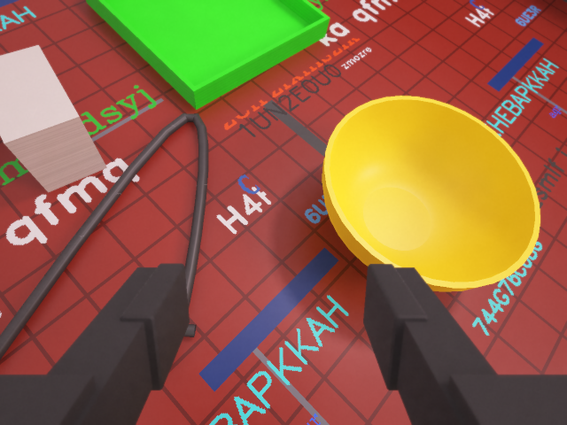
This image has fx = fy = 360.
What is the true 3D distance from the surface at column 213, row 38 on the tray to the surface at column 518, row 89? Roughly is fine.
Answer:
~28 centimetres
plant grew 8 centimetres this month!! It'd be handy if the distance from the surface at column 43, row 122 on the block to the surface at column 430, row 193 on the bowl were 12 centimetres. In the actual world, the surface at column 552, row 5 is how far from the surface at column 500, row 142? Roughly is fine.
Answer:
~31 centimetres
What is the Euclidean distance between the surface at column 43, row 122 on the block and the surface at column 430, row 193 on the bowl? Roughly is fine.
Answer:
~24 centimetres
